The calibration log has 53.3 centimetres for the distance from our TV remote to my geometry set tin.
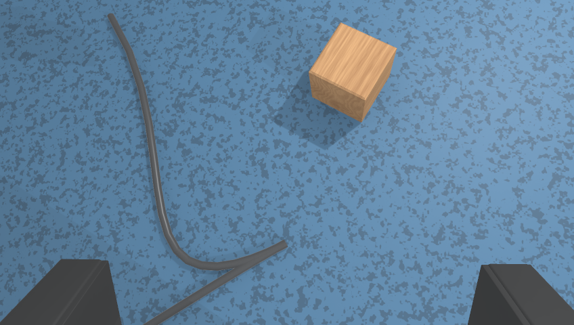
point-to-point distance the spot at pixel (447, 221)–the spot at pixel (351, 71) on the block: 11.3 centimetres
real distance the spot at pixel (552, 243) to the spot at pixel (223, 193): 21.2 centimetres
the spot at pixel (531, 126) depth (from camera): 26.5 centimetres
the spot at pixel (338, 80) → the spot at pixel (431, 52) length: 8.7 centimetres
